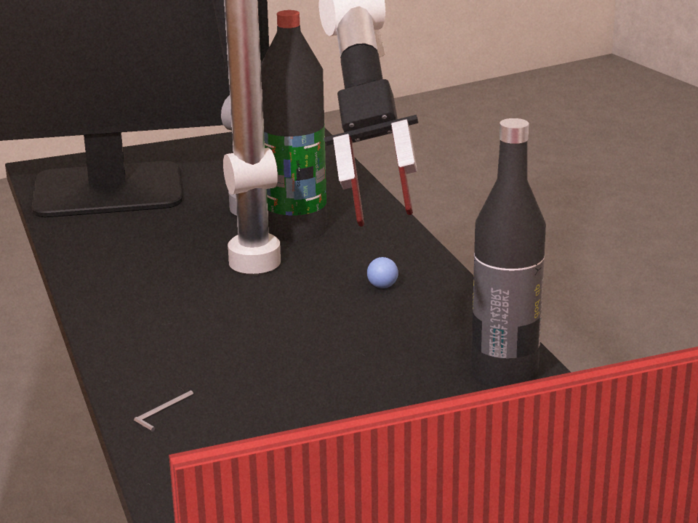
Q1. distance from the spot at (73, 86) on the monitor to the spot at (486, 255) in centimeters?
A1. 78.9 centimetres

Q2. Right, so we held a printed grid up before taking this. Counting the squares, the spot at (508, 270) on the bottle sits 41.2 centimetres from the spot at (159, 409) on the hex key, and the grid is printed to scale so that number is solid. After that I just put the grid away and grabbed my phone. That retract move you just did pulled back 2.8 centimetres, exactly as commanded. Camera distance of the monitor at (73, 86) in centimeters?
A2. 199.6 centimetres

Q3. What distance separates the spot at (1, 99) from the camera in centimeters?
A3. 198.8 centimetres

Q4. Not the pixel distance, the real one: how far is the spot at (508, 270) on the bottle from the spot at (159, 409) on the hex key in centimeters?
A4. 41.2 centimetres

